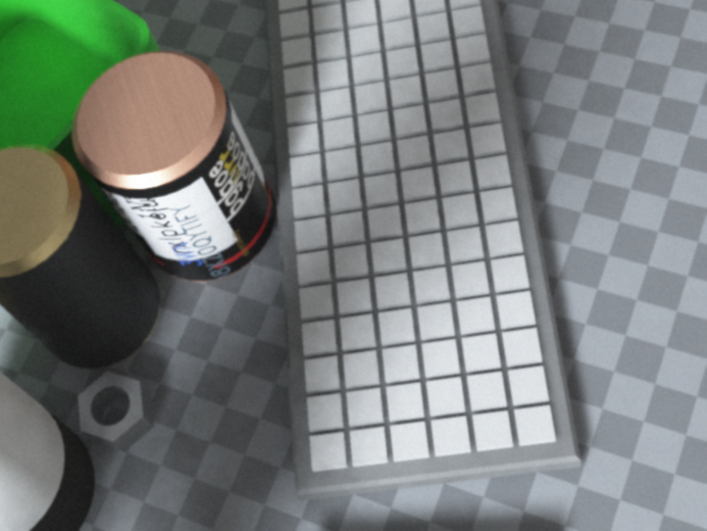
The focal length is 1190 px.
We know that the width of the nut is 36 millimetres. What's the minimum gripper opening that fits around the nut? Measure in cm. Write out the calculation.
Physical size = 3.6 cm (your figure)
No estimate is needed, so the answer is 3.6 cm.
